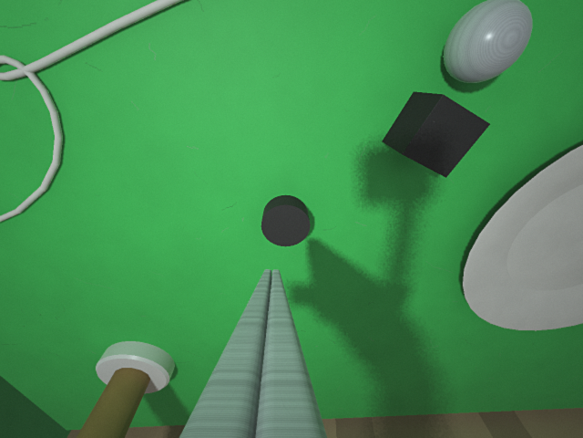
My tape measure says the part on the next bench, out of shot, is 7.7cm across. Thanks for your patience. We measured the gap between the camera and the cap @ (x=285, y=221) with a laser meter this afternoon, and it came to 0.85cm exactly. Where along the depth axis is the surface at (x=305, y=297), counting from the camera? Roughly 27cm from the viewpoint.
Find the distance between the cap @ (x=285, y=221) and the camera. Roughly 19.7cm. The 0.85cm figure must have the wrong number or unit.
